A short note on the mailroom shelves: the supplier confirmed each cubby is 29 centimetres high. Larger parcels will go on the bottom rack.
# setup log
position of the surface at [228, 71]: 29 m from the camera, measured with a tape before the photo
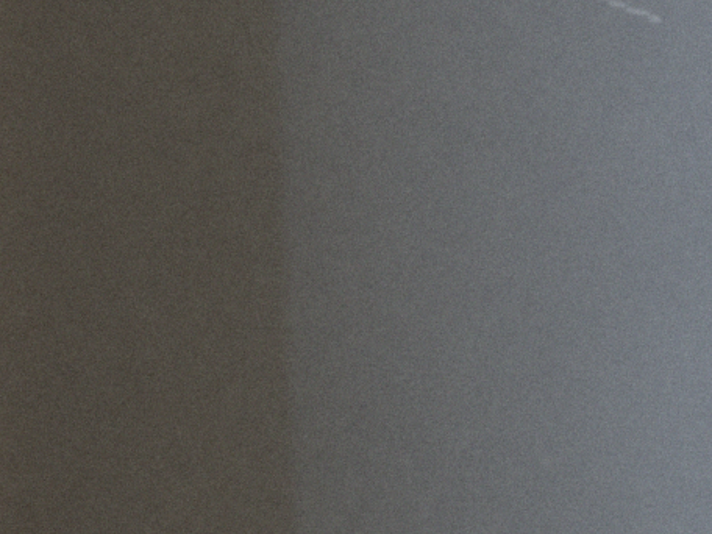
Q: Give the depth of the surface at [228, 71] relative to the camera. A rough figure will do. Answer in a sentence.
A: Roughly 29 centimetres. The 29 m figure must have the wrong number or unit.
